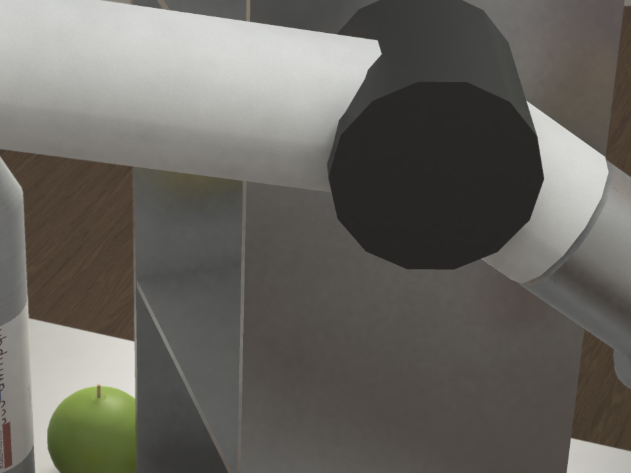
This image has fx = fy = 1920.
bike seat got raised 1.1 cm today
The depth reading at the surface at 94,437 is 131.1 cm.
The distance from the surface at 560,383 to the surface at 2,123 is 40.7 cm.
